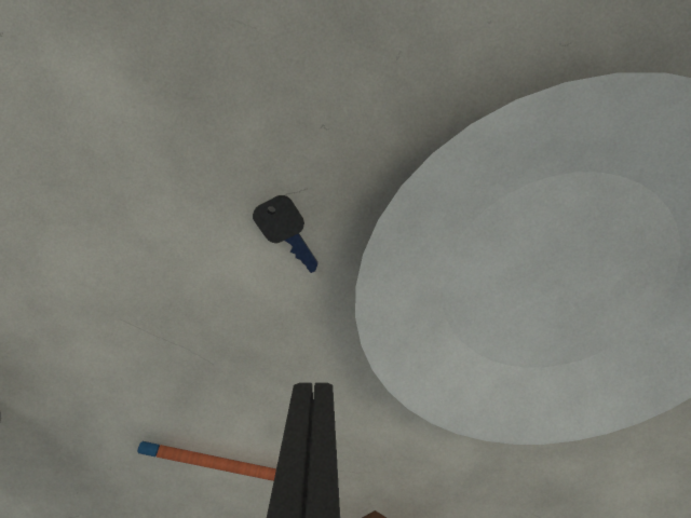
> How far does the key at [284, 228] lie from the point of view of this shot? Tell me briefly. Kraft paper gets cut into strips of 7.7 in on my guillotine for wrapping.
The distance between the lens and the key at [284, 228] is 8.4 in.
